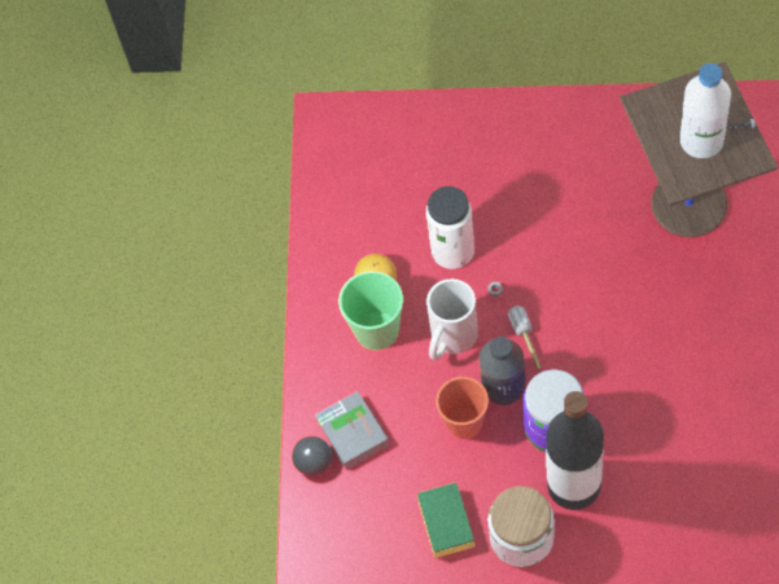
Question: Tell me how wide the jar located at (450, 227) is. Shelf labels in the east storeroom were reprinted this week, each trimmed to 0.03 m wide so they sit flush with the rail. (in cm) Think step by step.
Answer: Depth ~ 274.7 cm
Opposite edges: (429, 229), (472, 225)
Size in pixels = sqrt((472 - 429)**2 + (229 - 225)**2) = 43 px
Focal length ~ 1930 px
Physical size = depth * size in pixels / focal length = 274.7 * 43 / 1930 = 6.1 cm
